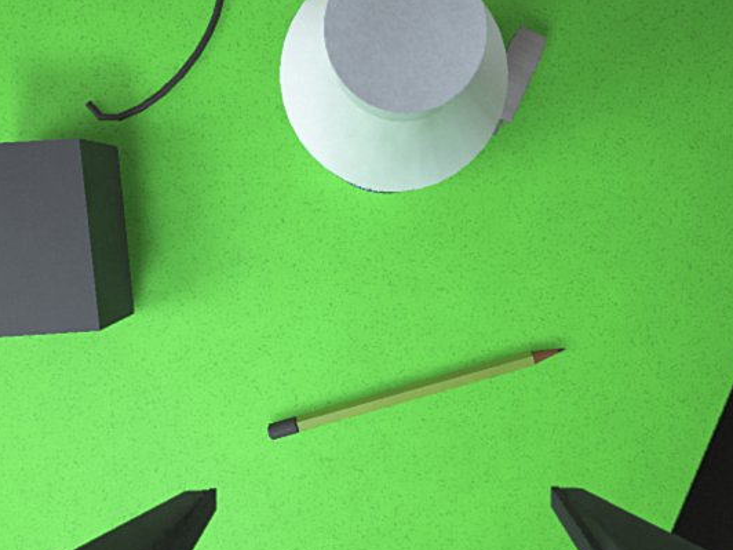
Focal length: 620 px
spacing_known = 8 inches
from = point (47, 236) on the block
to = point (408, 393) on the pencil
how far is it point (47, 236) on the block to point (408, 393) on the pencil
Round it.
It comes to 8 inches.
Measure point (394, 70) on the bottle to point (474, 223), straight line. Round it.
Straight line: 8 inches.
